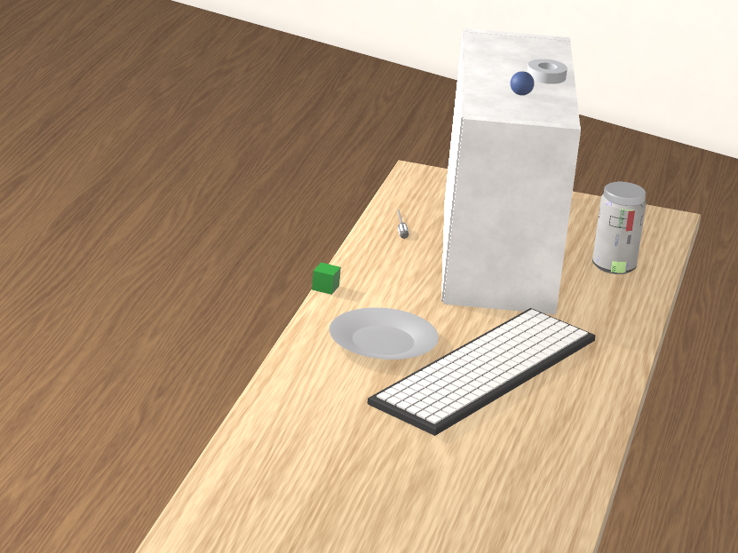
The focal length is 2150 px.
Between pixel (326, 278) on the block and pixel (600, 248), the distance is 0.5 m.
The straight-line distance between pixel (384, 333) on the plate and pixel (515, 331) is 0.21 m.
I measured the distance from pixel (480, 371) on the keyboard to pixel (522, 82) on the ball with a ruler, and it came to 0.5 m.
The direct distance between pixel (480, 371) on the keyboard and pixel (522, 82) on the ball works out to 0.5 m.
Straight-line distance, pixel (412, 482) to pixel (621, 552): 1.2 m.
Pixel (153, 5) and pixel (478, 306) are 3.39 m apart.
